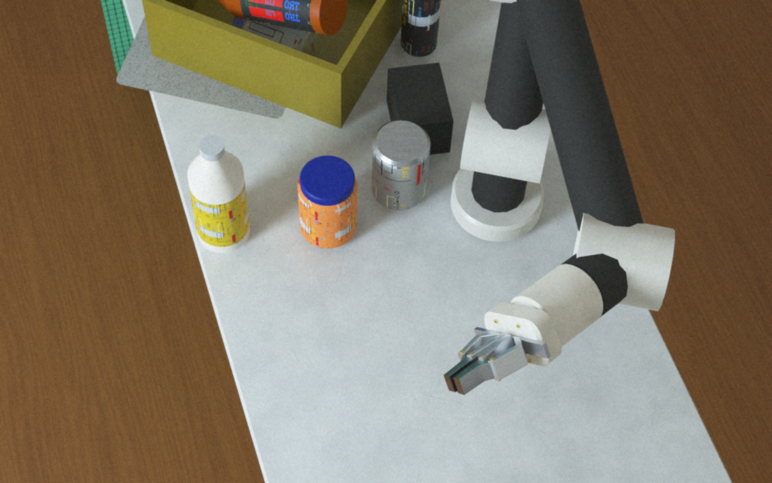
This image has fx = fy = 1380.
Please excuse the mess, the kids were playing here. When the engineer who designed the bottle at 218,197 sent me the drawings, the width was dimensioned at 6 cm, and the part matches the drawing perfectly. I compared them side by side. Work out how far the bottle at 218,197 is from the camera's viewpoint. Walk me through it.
Physical span = 6.0 cm (from the question)
Edges: (191, 197), (245, 190)
Span in pixels = sqrt((245 - 191)**2 + (197 - 190)**2) = 54 px
Depth = focal length * physical span / span in pixels = 1380 * 6.0 / 54 = 153.3 cm
